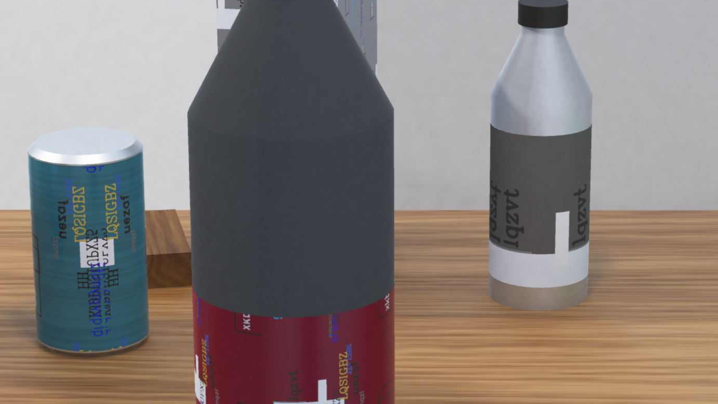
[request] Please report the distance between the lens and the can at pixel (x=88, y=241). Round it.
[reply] about 135 cm
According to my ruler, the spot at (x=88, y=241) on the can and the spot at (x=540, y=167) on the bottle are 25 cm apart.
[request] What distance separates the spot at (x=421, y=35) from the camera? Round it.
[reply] about 376 cm
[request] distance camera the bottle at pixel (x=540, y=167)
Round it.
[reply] about 129 cm
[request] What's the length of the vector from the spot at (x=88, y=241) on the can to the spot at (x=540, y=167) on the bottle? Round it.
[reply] 25 cm
